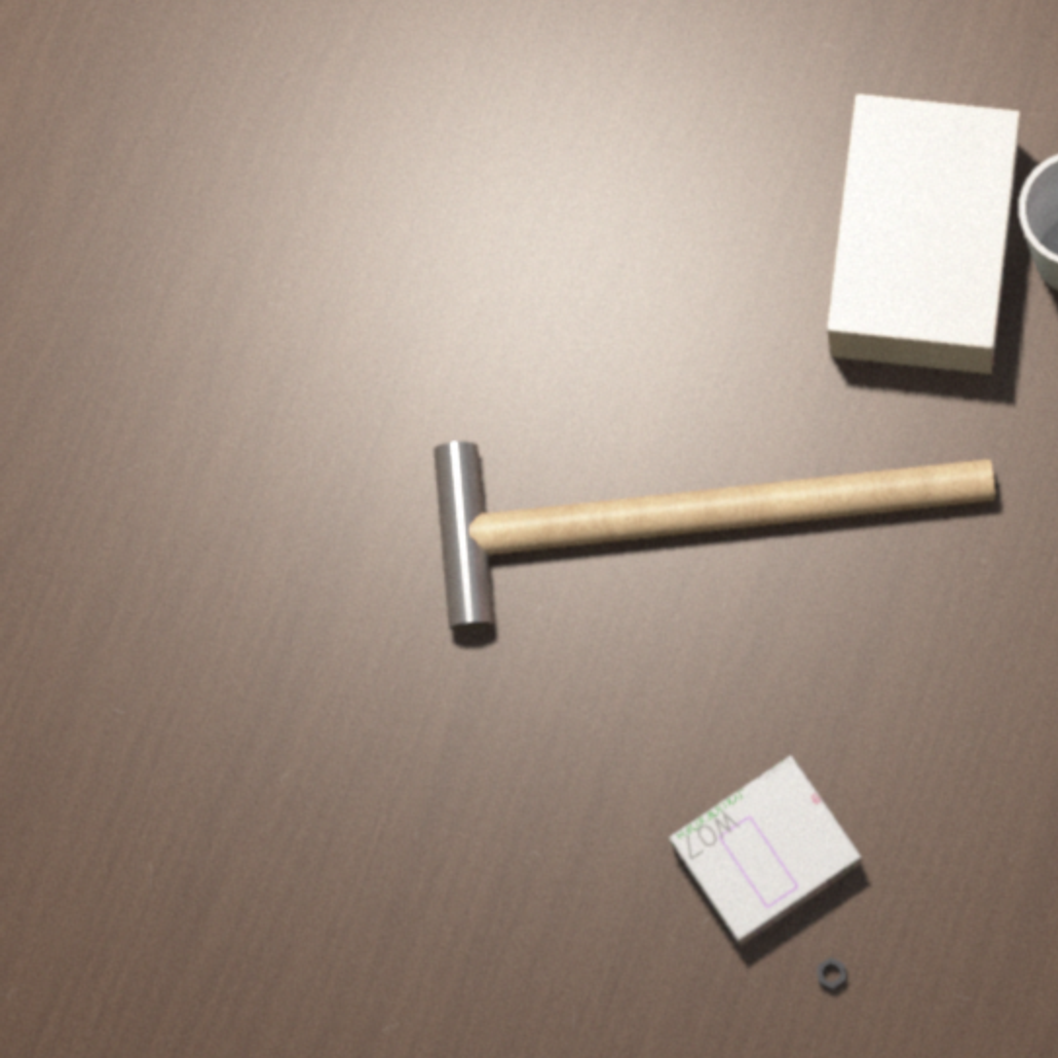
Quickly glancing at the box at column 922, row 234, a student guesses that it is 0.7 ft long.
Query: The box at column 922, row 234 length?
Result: about 0.5 ft
